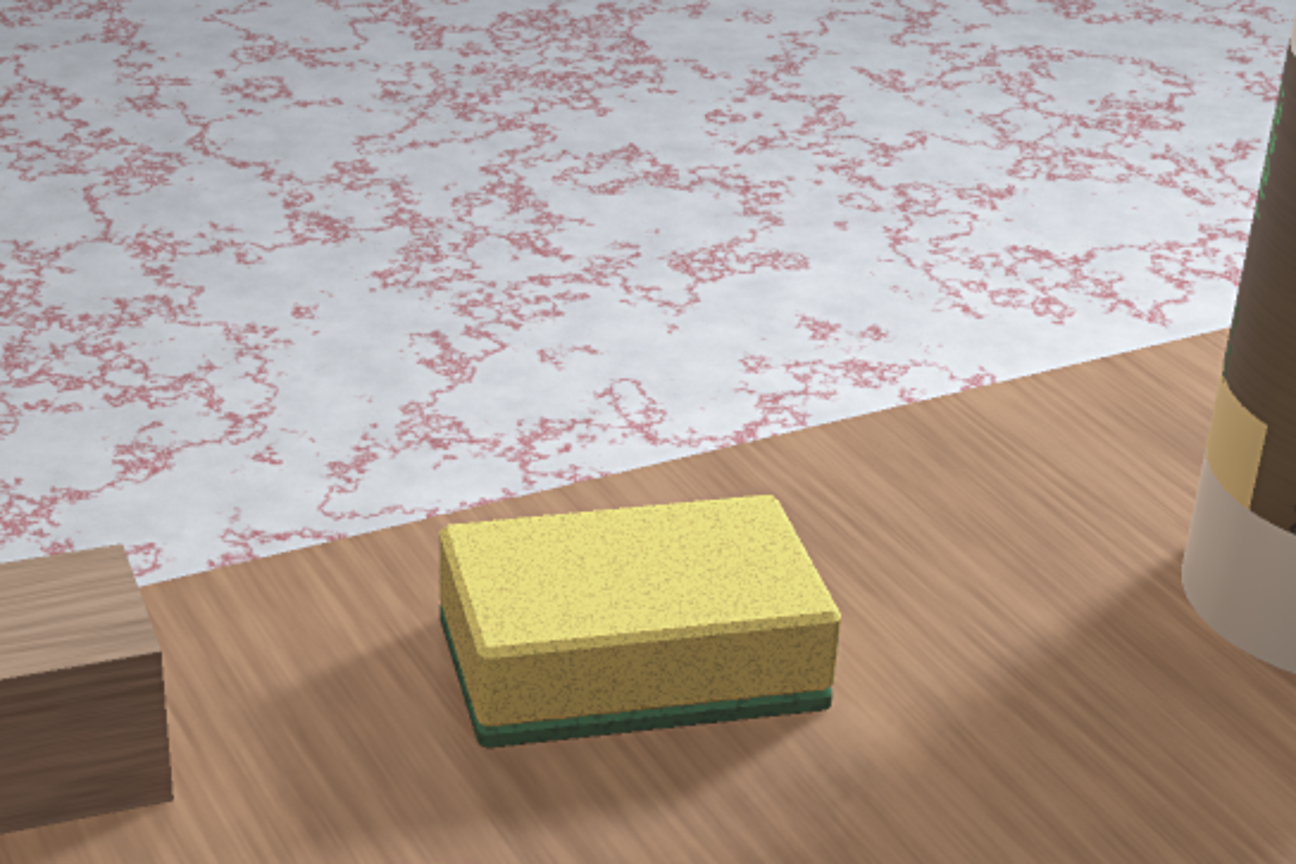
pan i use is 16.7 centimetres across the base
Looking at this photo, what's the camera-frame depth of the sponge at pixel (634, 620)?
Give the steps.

Real size ≈ 9.9 cm
Edge pixels: (445, 638), (832, 600)
Apparent size = √((832 − 445)² + (638 − 600)²) = 389 px
Focal length ≈ 2370 px
Distance = focal length × real size ÷ apparent size = 2370 × 9.9 ÷ 389 = 60.3 cm
